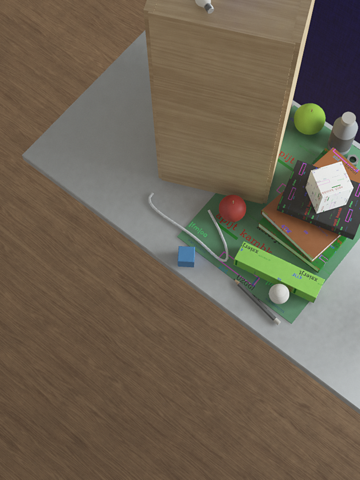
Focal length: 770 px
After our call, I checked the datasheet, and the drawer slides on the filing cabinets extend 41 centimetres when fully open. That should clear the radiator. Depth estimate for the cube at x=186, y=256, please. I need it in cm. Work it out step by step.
Physical span ≈ 3.4 cm
Endpoints: (178, 256), (194, 257)
Span in the image = √((194 - 178)² + (257 - 256)²) = 16 px
Distance = focal length × physical span / span in the image = 770 × 3.4 / 16 = 163.6 cm
